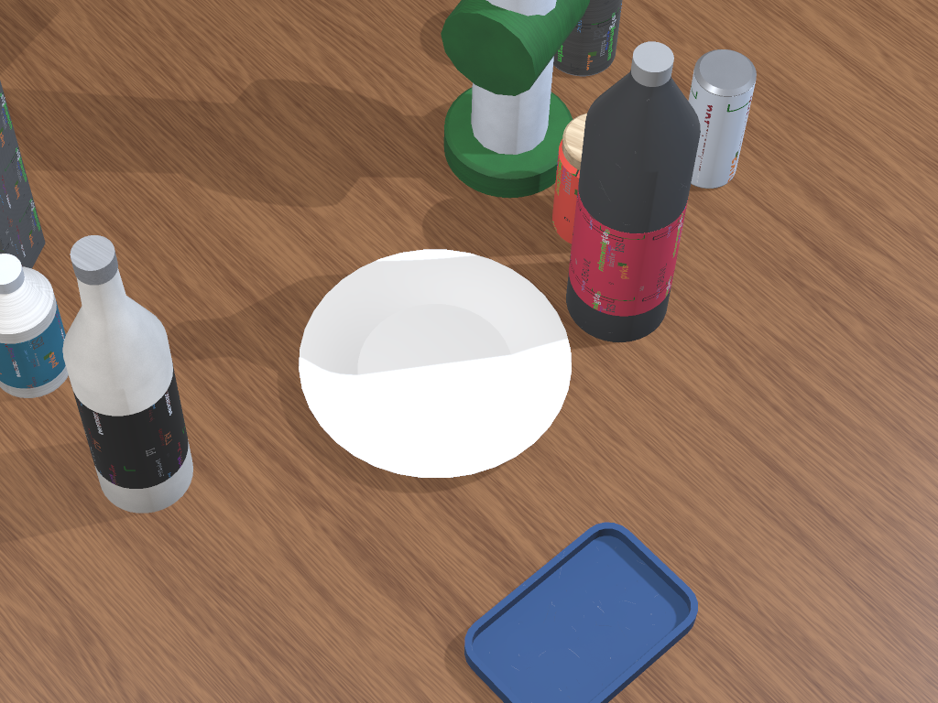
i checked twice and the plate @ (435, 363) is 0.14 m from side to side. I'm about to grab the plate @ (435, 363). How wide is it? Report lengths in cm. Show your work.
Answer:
Real size = 14.0 cm, as given
Answer: 14.0 cm
